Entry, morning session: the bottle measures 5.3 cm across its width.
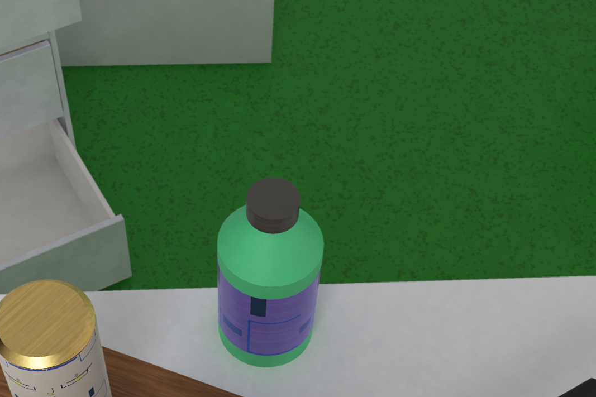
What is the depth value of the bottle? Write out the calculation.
Real size = 5.3 cm (as stated)
Edges: (217, 272), (320, 272)
Size in pixels = 320 - 217 = 103 px
Focal length ≈ 1000 px
Distance from the camera = focal length · real size / size in pixels = 1000 · 5.3 / 103 = 51.5 cm
